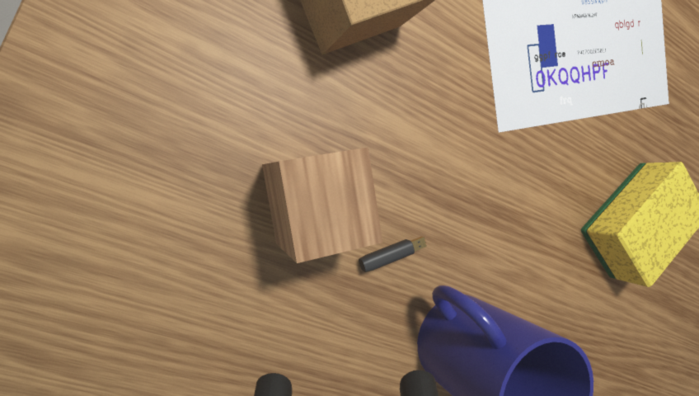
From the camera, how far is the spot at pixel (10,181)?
about 242 mm
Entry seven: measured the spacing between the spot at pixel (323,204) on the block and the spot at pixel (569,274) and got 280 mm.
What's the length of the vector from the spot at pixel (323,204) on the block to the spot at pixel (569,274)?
280 mm
